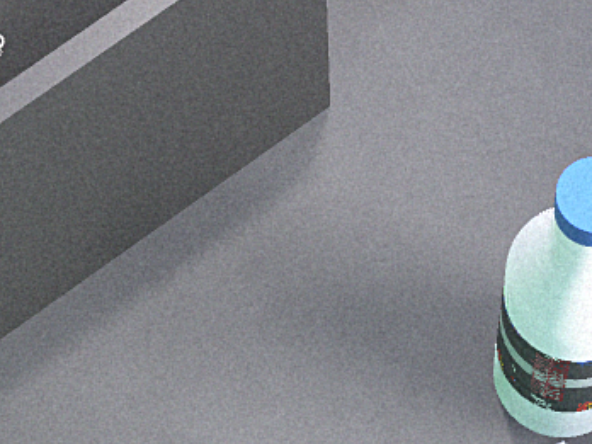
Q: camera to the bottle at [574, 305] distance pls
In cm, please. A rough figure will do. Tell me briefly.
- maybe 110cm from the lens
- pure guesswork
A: About 123cm from the camera.
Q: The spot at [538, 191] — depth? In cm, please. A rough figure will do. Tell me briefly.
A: About 142cm from the camera.
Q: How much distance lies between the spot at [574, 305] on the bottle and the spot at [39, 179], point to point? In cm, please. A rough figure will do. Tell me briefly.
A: It comes to 22cm.
